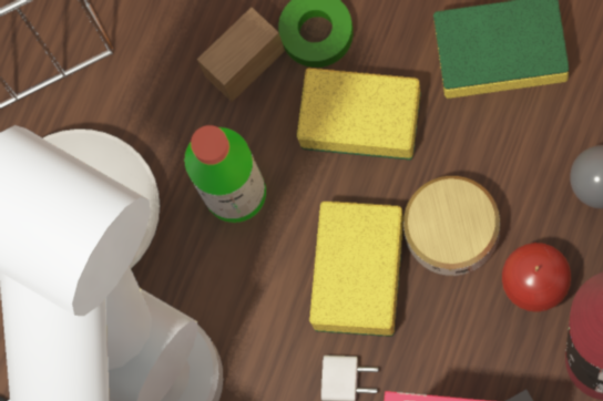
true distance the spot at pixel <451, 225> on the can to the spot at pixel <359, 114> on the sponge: 0.13 m
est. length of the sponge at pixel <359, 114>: 0.1 m
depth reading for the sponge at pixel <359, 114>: 1.78 m
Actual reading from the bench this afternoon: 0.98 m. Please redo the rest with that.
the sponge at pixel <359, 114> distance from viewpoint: 0.98 m
